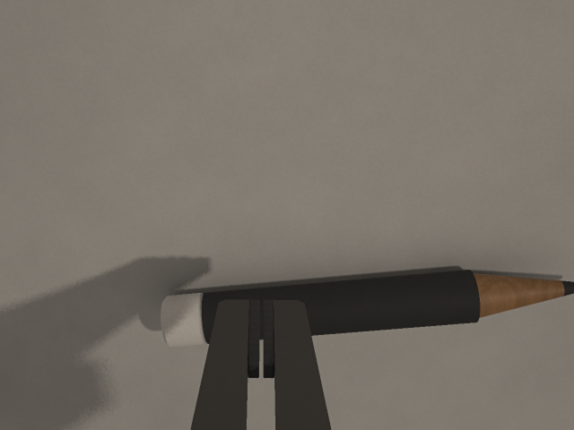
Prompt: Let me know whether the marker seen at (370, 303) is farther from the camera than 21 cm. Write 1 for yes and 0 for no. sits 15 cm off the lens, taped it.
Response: 0

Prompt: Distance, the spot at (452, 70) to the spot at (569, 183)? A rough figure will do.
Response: about 4 cm

